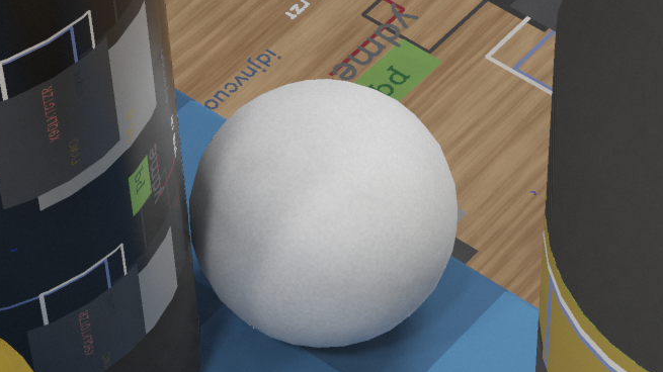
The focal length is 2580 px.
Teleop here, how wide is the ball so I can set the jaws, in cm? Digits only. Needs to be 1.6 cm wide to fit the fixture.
5.5
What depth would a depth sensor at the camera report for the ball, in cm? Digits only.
51.8
